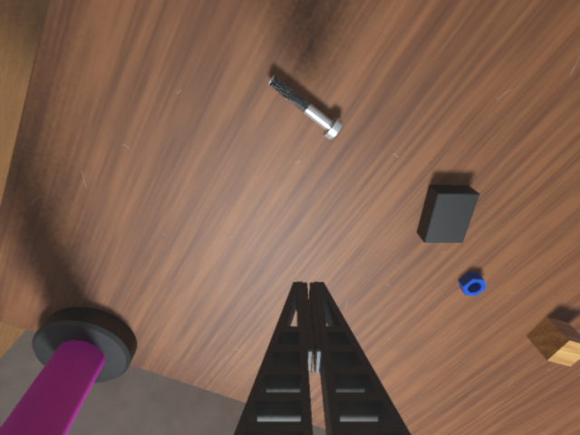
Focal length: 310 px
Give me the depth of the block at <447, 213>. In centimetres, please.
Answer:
About 24.1 cm from the camera.
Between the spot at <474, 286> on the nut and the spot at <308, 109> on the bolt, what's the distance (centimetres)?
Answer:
Somewhere around 23.1 cm.
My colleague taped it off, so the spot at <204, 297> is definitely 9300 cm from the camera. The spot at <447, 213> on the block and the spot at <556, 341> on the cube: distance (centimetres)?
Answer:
Somewhere around 20.1 cm.
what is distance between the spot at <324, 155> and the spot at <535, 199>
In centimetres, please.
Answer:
Roughly 18.1 cm in a straight line.
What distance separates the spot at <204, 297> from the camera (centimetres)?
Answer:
I think there's been a mix-up: it looks like 29.7 cm, not 9300 cm.
